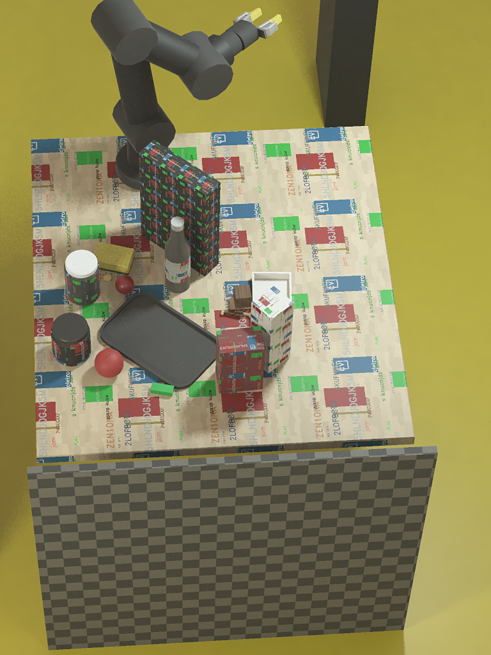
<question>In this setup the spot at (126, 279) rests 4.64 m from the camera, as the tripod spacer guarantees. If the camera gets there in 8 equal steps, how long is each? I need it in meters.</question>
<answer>0.58 m</answer>
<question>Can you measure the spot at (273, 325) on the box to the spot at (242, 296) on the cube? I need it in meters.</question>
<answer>0.24 m</answer>
